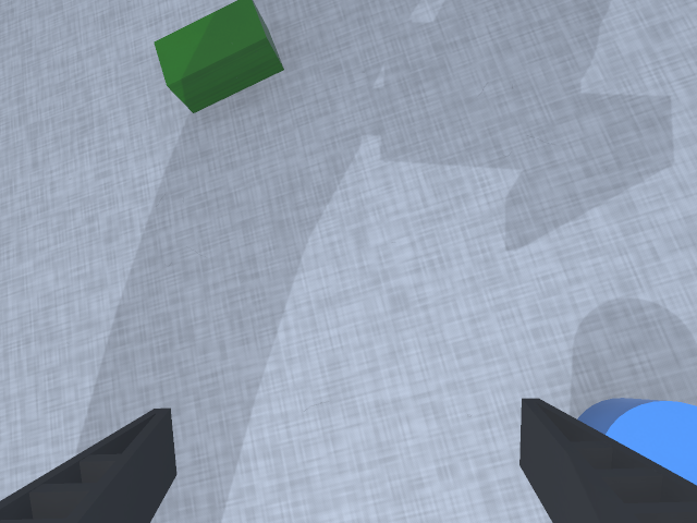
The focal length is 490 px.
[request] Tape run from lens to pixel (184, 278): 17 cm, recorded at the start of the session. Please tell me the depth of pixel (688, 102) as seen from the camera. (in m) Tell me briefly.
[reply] Pixel (688, 102) is at a depth of 0.148 meters.
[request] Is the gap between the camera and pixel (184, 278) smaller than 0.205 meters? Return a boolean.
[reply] true
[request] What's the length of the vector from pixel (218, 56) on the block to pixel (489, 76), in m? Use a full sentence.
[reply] The direct distance between pixel (218, 56) on the block and pixel (489, 76) works out to 0.092 meters.
